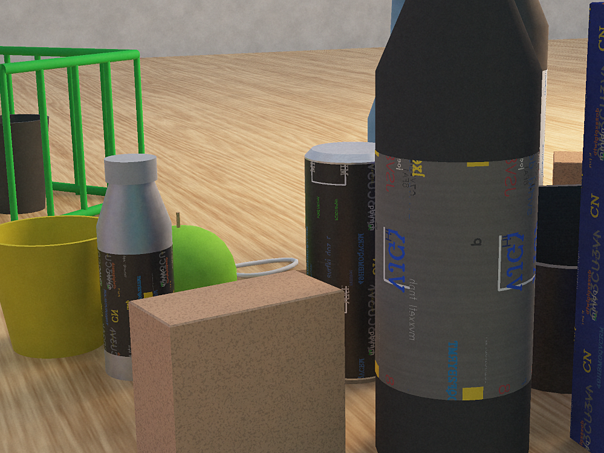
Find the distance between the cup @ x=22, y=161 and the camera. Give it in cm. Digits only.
104.8
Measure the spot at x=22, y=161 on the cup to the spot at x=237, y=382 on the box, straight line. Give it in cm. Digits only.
64
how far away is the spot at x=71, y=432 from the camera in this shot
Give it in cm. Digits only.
55
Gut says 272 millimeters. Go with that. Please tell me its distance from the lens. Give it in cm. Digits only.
55
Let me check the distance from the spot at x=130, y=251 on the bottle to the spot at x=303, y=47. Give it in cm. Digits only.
277.7
